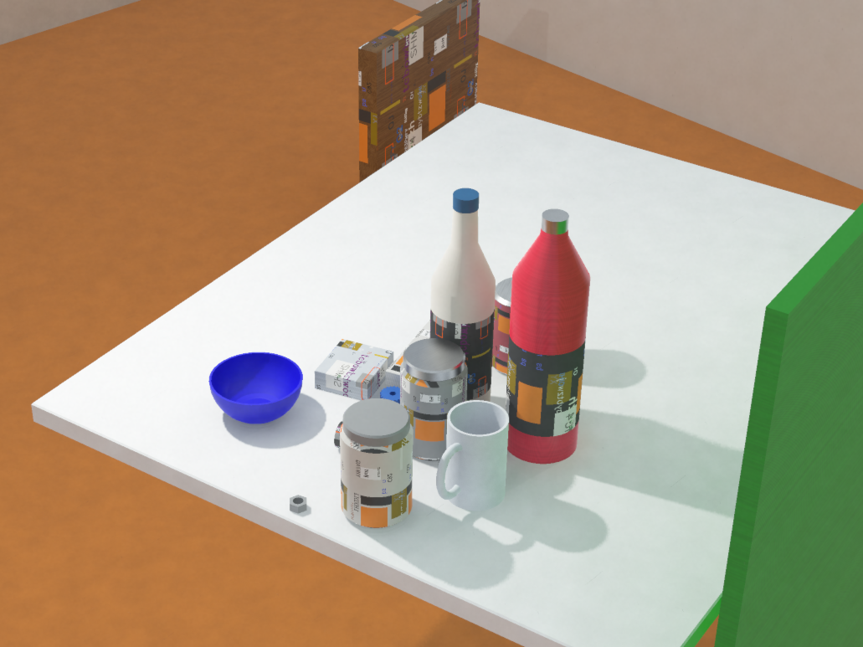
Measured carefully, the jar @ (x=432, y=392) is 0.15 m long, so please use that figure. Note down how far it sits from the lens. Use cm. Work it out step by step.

True size = 15.0 cm (your figure)
Edge pixels: (434, 338), (434, 460)
Size in pixels = 460 - 338 = 122 px
Focal length ~ 1660 px
Depth = focal length * true size / size in pixels = 1660 * 15.0 / 122 = 204.1 cm
